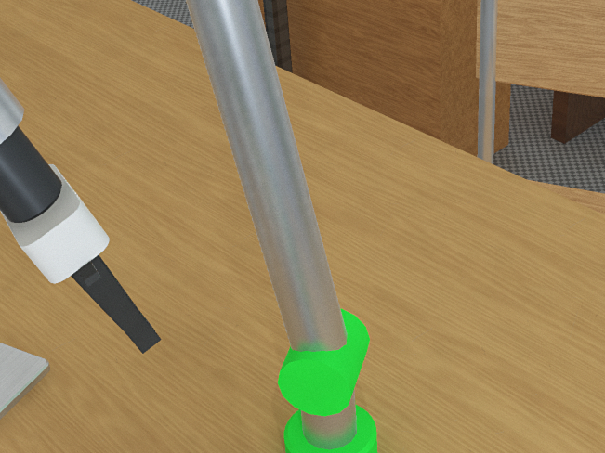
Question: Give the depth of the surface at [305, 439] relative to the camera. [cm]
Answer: The camera is 108.4 centimeters from the surface at [305, 439].

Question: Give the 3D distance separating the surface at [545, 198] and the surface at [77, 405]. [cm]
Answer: My estimate is 63 centimeters.

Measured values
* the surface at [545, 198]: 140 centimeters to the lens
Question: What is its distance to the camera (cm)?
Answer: 140 centimeters, as you mentioned.

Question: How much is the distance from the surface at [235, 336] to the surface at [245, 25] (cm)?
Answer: Straight line: 48.7 centimeters.

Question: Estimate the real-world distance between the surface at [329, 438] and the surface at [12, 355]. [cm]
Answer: I get 37.7 centimeters.

